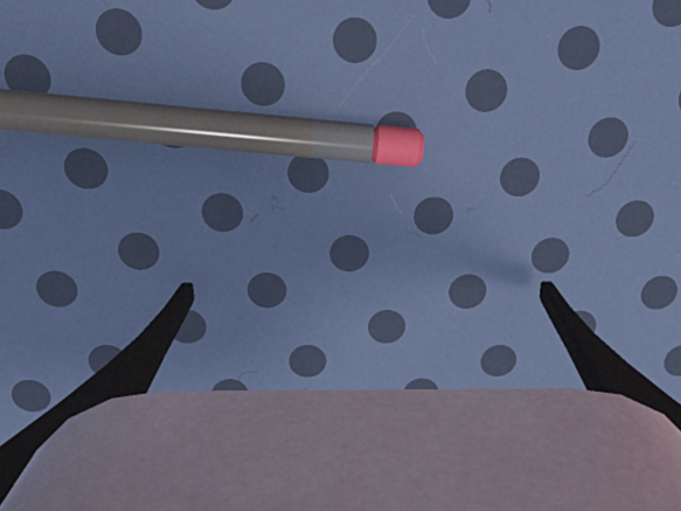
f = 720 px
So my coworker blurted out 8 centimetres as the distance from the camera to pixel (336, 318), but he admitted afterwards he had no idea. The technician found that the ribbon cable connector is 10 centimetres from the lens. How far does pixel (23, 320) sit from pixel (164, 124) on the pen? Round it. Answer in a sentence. They're about 5 centimetres apart.
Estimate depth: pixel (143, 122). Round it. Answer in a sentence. It's about 13 centimetres away.
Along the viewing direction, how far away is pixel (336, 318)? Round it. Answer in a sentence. Pixel (336, 318) sits about 15 centimetres away.
